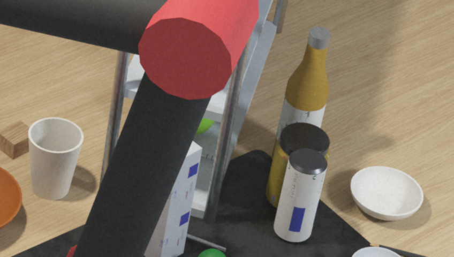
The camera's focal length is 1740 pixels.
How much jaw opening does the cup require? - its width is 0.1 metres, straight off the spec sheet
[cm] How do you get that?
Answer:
True span ≈ 10.0 cm (your figure)
Answer: 10.0 cm
